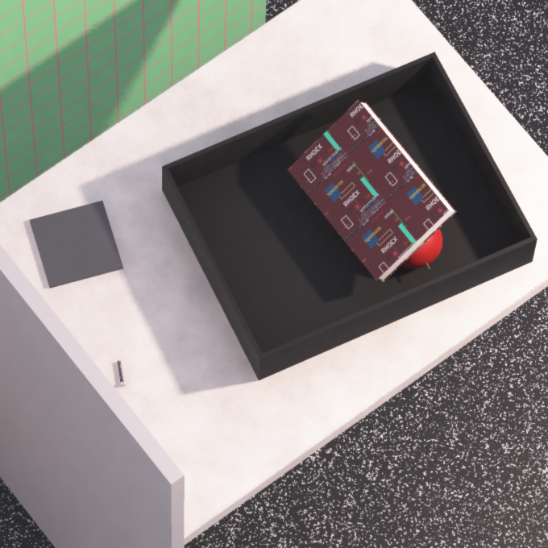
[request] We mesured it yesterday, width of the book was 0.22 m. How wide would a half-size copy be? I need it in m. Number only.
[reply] 0.11
